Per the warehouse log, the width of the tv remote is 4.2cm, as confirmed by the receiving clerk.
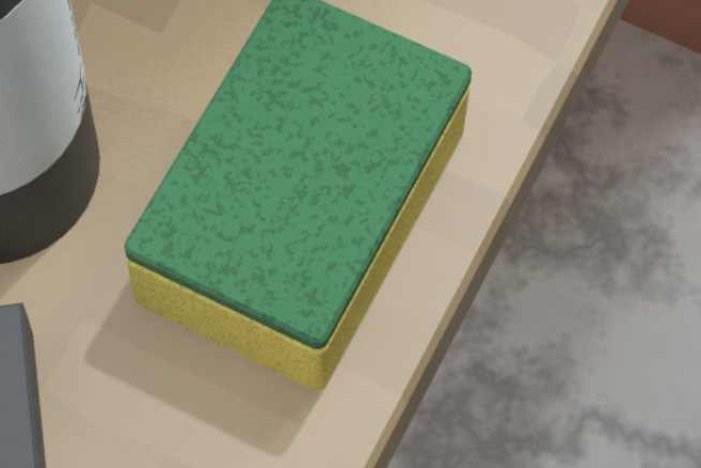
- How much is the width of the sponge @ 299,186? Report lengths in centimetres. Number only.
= 6.3
